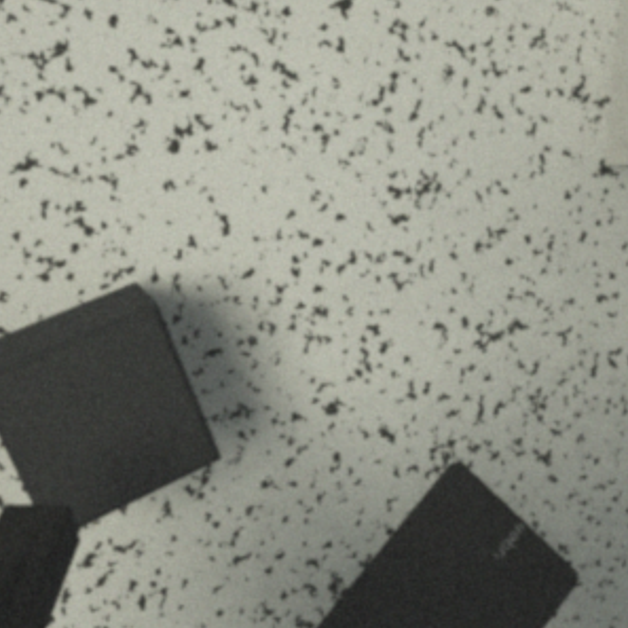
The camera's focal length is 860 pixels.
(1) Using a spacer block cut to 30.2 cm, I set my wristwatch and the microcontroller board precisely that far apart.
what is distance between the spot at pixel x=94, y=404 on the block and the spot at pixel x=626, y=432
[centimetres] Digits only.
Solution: 14.4
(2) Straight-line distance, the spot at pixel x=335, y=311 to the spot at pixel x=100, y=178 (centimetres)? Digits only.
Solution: 5.8
